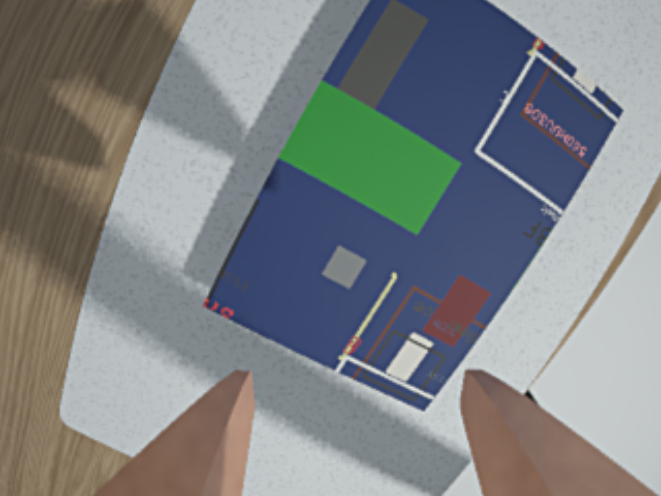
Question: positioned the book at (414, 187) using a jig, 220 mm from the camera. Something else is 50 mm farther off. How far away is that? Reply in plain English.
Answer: That would be 270 mm.

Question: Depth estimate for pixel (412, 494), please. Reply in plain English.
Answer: Depth: 300 mm.

